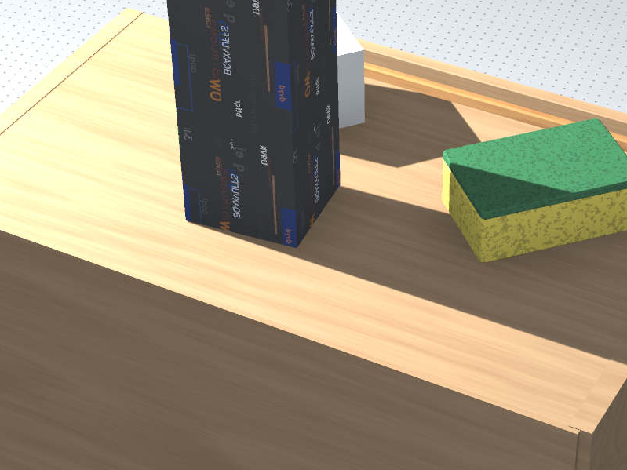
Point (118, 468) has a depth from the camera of 127.3 cm.
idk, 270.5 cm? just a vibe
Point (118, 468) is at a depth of 127.3 cm.
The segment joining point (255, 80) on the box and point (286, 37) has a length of 4 cm.
